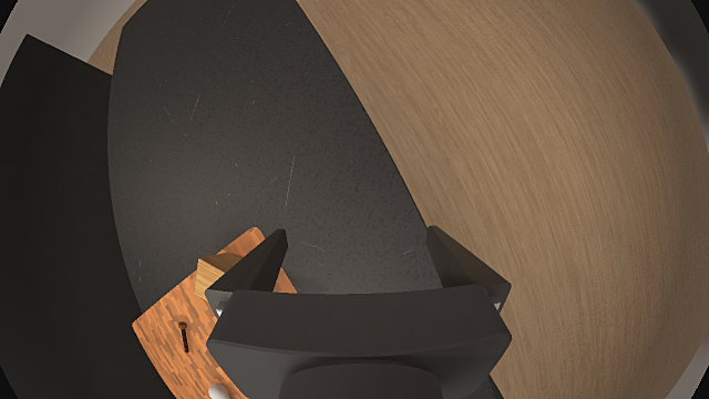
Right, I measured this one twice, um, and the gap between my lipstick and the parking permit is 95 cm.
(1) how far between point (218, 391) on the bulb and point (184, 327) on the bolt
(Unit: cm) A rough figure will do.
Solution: 11
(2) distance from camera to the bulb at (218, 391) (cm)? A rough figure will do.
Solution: 24
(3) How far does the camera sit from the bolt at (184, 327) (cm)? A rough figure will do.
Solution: 27
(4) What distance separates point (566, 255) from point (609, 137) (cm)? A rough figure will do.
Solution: 84
